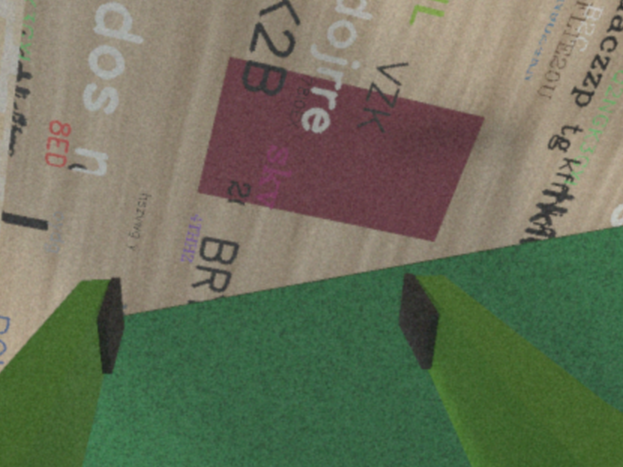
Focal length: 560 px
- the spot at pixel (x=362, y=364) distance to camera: 26 cm
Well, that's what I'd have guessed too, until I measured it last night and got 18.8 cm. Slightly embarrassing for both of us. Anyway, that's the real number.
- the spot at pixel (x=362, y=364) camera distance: 18.8 cm
